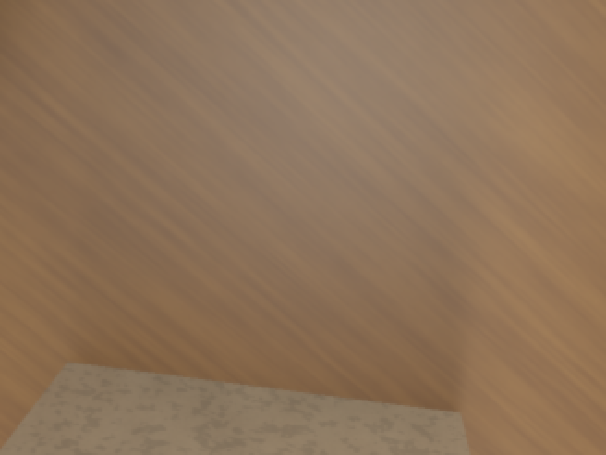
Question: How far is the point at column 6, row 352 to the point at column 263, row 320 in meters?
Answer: Around 0.045m.

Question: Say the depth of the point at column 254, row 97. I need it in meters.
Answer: 0.144m.

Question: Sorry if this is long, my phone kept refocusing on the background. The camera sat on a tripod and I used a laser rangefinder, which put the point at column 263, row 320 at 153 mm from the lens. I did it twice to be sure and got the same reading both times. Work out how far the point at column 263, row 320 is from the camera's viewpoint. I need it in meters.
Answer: It's 0.153m, as stated.

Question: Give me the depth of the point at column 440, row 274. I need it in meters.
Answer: That's 0.149m.

